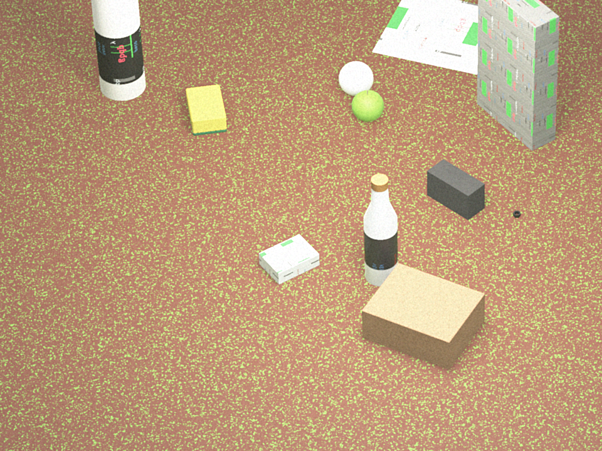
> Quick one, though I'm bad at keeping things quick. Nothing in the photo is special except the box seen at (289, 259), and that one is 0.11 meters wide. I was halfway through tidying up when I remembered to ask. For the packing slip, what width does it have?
It's 0.11 meters, as stated.
